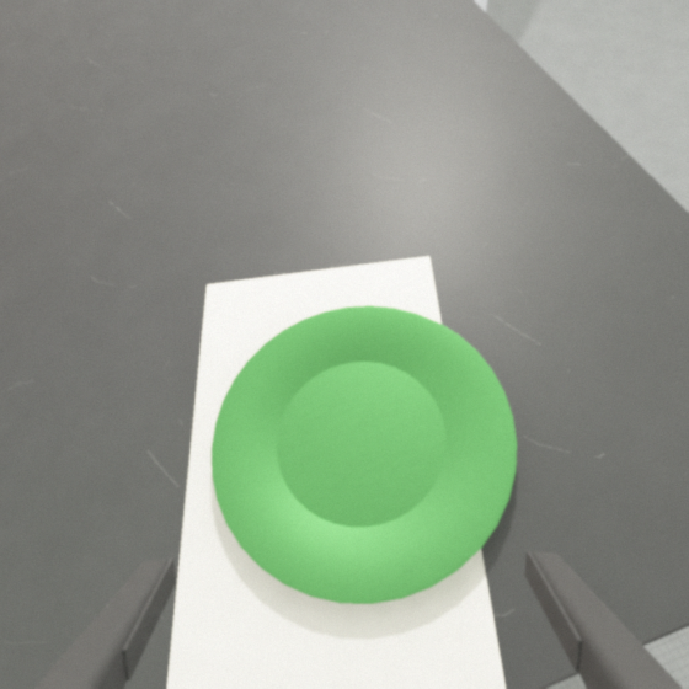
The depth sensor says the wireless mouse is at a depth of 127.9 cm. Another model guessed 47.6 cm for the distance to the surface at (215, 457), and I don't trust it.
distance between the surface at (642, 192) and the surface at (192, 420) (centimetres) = 47
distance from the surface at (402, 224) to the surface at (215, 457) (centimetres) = 28.4
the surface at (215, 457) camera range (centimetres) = 38.9
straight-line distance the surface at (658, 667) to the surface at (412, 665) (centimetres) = 28.3
